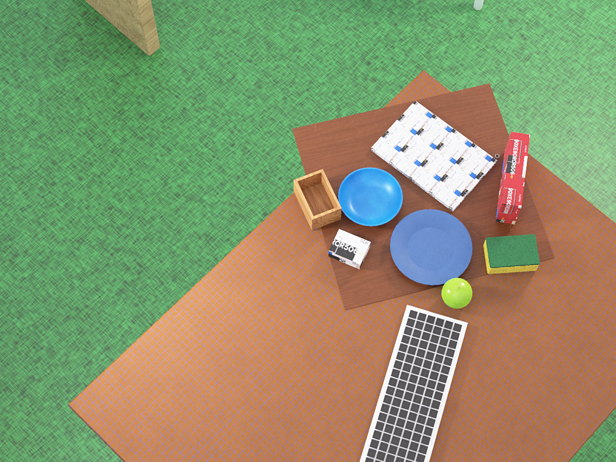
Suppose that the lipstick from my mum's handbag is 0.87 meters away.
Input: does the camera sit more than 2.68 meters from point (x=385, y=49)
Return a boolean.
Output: true
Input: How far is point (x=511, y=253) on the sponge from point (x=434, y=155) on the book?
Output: Just about 0.29 meters.
